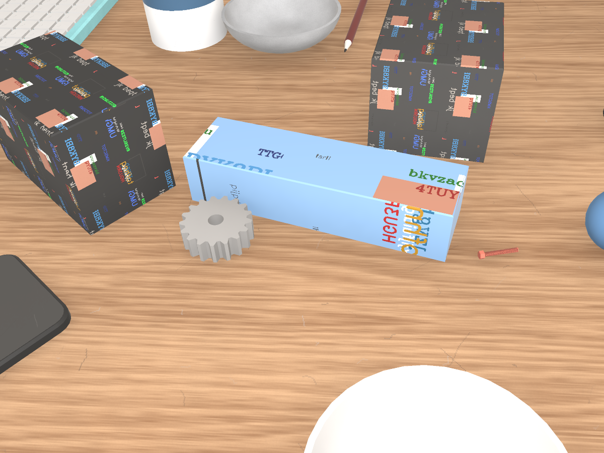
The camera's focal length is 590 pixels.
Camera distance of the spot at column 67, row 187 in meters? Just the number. 0.362
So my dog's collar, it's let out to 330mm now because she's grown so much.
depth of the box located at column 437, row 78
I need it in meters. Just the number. 0.386
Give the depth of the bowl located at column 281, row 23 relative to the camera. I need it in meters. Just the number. 0.59
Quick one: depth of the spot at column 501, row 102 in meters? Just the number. 0.478
